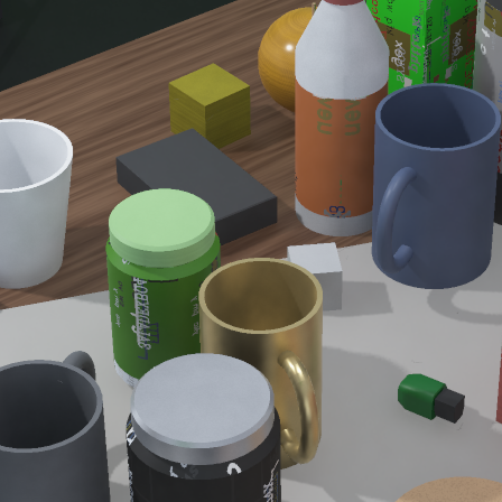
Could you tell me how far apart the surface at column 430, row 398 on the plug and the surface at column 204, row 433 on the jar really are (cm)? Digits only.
18.9
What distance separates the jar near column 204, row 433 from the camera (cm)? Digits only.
96.9
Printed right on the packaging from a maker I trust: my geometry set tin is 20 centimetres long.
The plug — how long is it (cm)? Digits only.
3.9
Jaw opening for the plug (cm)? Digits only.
2.1
